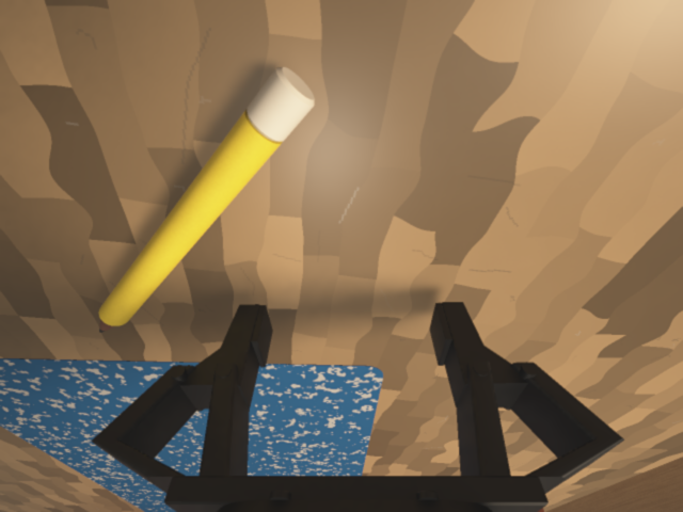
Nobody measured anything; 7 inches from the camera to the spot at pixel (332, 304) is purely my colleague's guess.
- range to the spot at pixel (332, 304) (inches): 5.6
